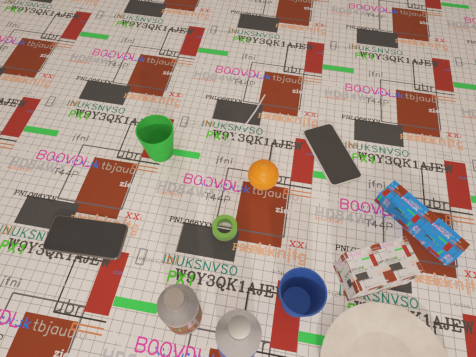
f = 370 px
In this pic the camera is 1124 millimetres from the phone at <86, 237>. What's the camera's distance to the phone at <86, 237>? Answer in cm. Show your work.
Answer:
Distance from the camera ≈ 112.4 cm, as given
So the depth is 112.4 cm.
